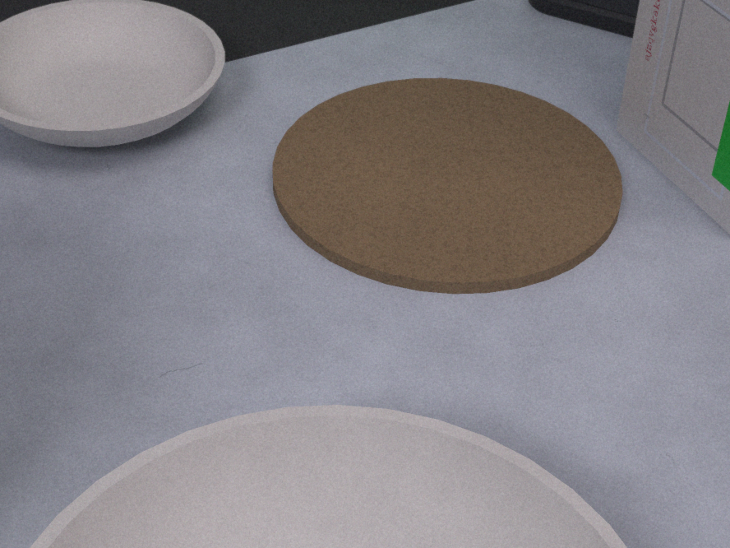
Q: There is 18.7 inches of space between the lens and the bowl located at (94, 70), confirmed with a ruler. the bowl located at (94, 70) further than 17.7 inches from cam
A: yes
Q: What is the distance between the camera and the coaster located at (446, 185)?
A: 16.7 inches
